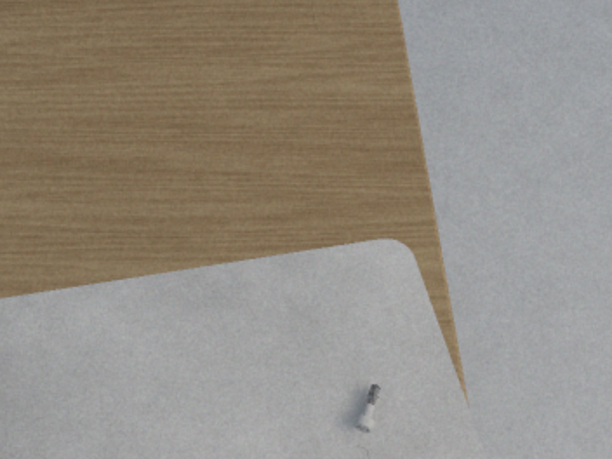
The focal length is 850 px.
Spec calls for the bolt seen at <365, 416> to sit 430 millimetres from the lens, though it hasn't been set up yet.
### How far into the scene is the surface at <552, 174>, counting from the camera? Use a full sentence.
The range from the camera to the surface at <552, 174> is 1616 millimetres.

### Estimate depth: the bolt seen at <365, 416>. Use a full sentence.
Along the camera's viewing axis, the bolt seen at <365, 416> is 335 millimetres out.

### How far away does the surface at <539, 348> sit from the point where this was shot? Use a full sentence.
Measured from the camera, the surface at <539, 348> is 1423 millimetres away.

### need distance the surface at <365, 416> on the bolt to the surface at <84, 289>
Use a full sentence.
A straight line from the surface at <365, 416> on the bolt to the surface at <84, 289> would be 129 millimetres long.

